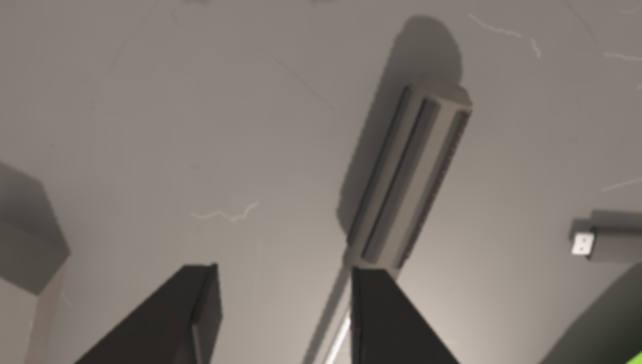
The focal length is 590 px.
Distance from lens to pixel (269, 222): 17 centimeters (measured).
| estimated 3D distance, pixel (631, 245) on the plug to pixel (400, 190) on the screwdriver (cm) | 8 |
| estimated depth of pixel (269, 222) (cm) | 17 |
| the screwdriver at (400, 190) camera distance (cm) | 14.6 |
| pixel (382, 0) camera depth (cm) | 14.5 |
